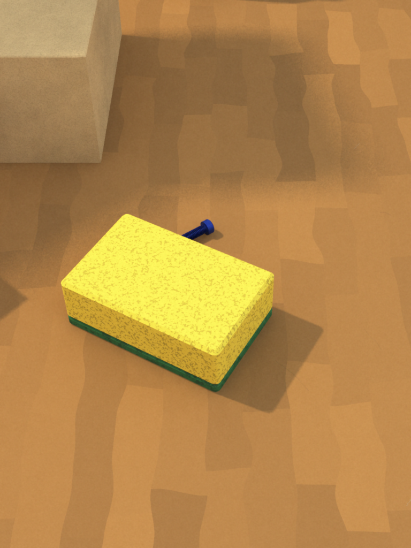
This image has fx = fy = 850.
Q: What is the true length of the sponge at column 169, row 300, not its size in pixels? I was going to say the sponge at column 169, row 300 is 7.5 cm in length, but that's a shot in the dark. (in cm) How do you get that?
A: Depth ≈ 46.9 cm
Edges: (84, 256), (255, 338)
Apparent size = √((255 − 84)² + (338 − 256)²) = 190 px
True size = depth × apparent size / focal length = 46.9 × 190 / 850 = 10.5 cm
